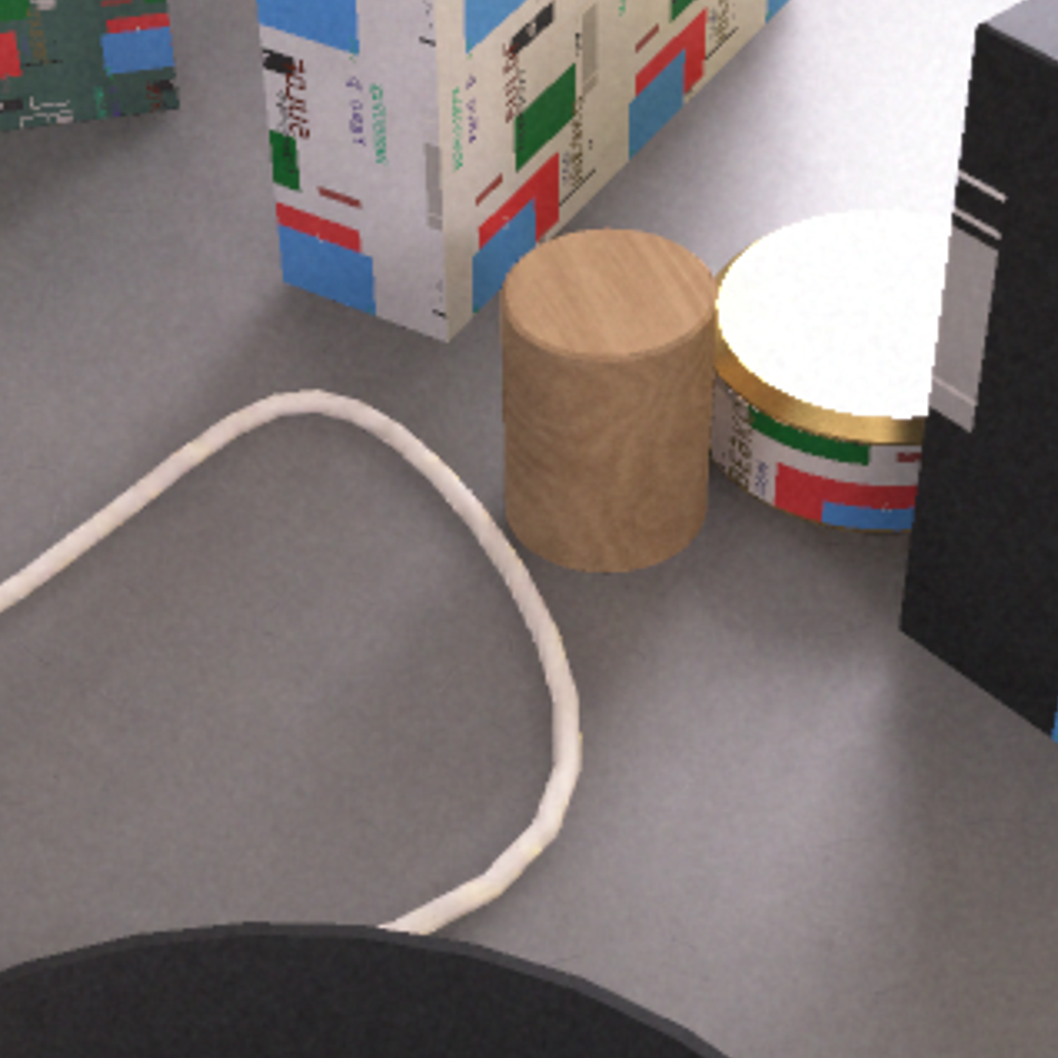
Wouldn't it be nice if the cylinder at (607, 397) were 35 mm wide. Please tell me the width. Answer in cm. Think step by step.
Depth ≈ 58.0 cm
Edges: (504, 400), (710, 400)
Size in the image = 710 - 504 = 206 px
Focal length ≈ 2630 px
Physical size = depth × size in the image / focal length = 58.0 × 206 / 2630 = 4.5 cm
